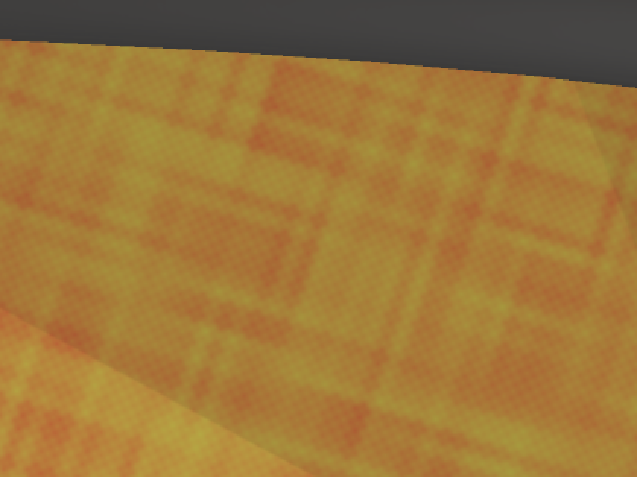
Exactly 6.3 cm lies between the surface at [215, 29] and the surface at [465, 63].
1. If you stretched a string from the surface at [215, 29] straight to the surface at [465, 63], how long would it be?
According to the information above, 6.3 cm.
